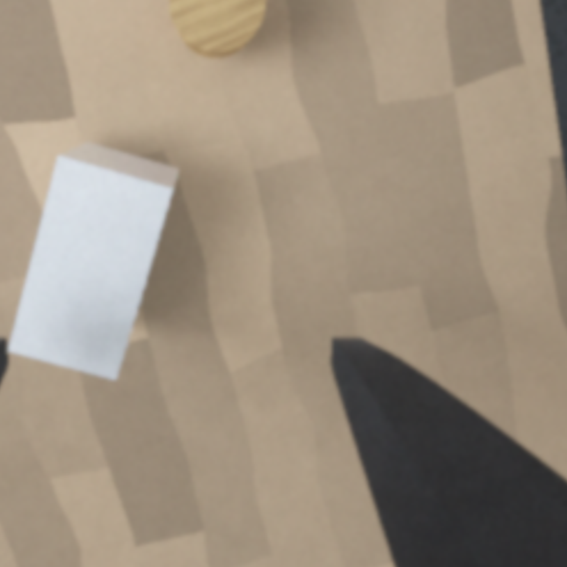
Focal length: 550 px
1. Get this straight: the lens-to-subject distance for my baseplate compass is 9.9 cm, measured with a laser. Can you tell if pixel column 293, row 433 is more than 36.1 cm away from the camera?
No.
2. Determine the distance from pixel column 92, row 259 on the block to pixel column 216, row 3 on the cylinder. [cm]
9.2 cm.
